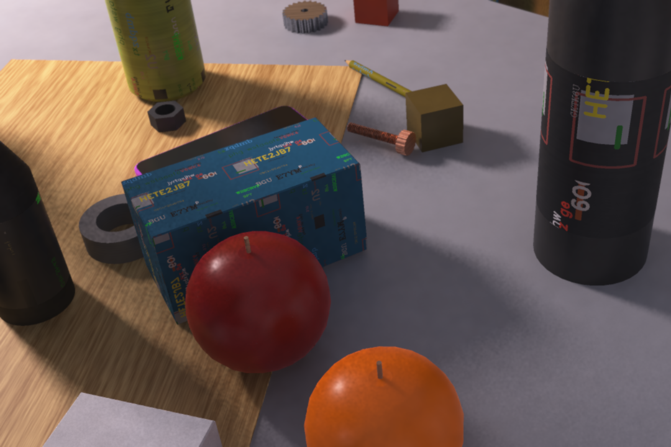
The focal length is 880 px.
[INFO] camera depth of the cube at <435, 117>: 67.8 centimetres.
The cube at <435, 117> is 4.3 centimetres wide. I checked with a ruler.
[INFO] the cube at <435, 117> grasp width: 4.3 centimetres.
